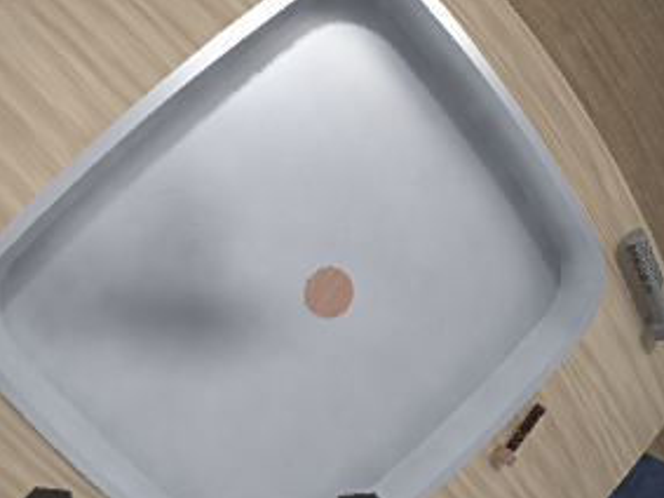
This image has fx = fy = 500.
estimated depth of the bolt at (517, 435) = 26.1cm
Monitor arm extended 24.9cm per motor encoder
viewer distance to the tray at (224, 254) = 21.4cm
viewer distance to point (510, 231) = 25.5cm
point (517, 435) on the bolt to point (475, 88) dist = 18.4cm
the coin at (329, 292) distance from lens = 22.6cm
